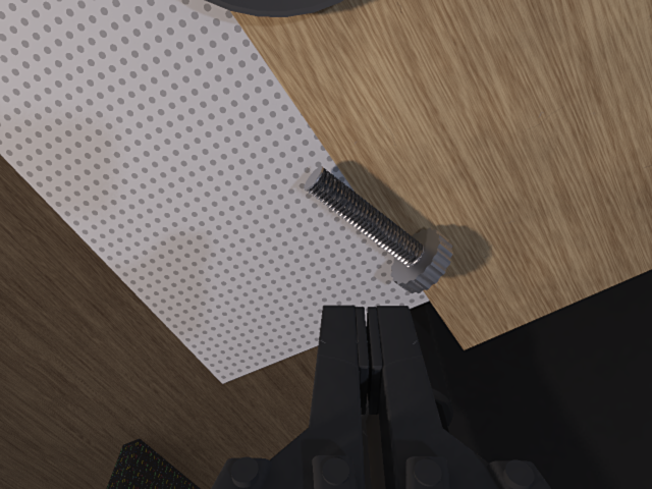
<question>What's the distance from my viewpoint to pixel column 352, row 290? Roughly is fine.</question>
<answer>0.4 m</answer>
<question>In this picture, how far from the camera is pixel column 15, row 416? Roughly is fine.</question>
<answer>1.88 m</answer>
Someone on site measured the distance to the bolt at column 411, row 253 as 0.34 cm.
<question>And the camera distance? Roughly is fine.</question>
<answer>About 0.34 m, going by the photo. Is 0.34 cm a typo?</answer>
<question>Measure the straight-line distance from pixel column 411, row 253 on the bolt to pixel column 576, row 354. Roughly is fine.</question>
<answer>0.37 m</answer>
